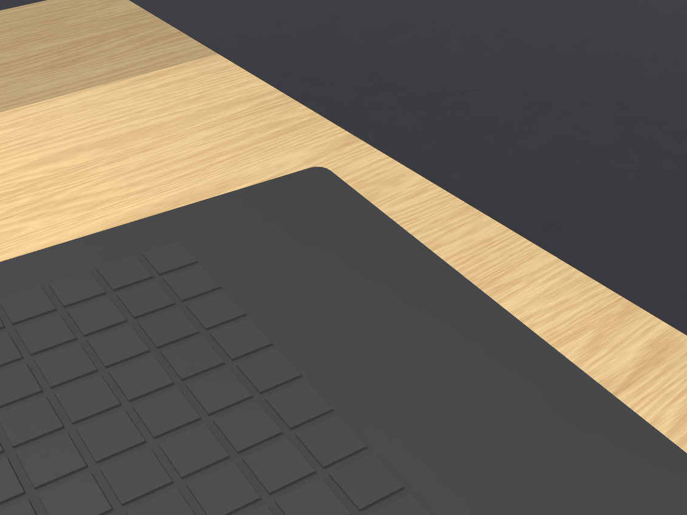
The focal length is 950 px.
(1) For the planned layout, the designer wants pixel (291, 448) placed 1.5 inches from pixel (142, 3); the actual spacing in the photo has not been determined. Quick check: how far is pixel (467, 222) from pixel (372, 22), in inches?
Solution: 74.2 inches
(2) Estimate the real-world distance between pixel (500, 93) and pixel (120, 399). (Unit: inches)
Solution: 68.2 inches
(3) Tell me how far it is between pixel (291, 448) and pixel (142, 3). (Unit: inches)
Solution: 84.5 inches
